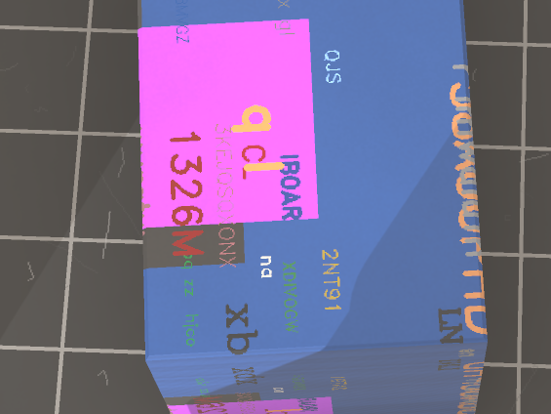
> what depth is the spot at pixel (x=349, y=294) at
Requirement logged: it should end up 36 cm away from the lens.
Roughly 40 cm.
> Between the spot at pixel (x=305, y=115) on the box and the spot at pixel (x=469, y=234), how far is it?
Roughly 4 cm.
